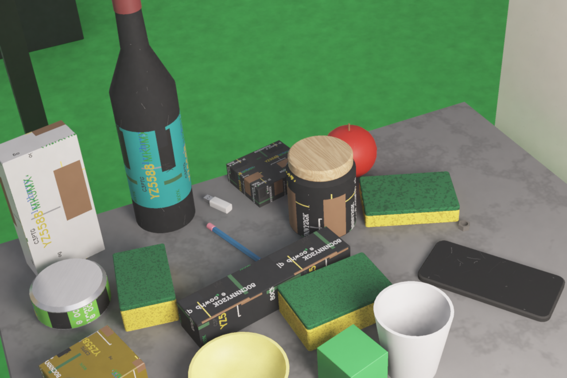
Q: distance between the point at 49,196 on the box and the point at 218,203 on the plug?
220 mm.

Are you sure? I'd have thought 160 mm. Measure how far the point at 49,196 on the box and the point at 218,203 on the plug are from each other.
220 mm.

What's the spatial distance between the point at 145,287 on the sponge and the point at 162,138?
172 mm.

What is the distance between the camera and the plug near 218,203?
1055 mm.

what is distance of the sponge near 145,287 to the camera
901 mm.

